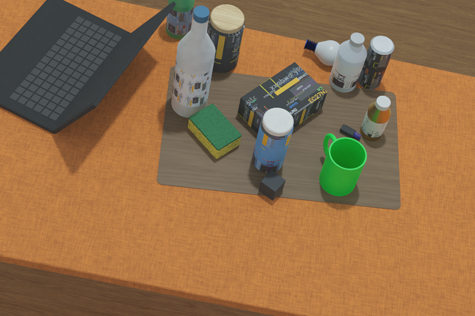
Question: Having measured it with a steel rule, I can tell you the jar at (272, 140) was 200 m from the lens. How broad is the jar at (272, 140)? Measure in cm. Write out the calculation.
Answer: 200 m can't be right, so I'll go by the picture.
Depth ≈ 194.8 cm
Edge pixels: (257, 135), (288, 145)
Size in pixels = √((288 − 257)² + (145 − 135)²) = 33 px
Focal length ≈ 980 px
Real size = depth × size in pixels ÷ focal length = 194.8 × 33 ÷ 980 = 6.6 cm
